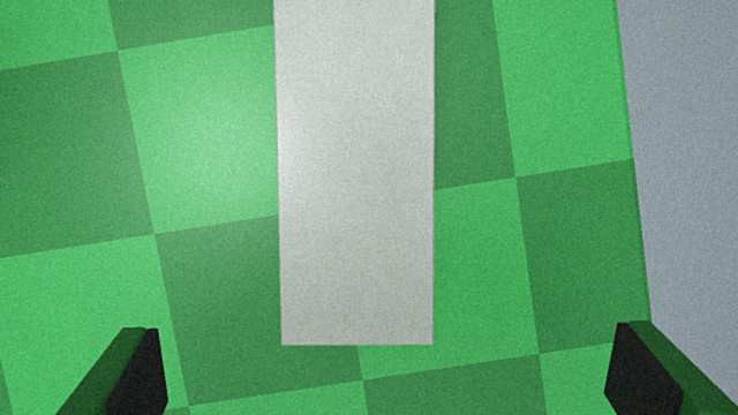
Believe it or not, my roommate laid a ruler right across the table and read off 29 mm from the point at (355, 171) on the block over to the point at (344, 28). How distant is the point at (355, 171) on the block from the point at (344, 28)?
29 mm
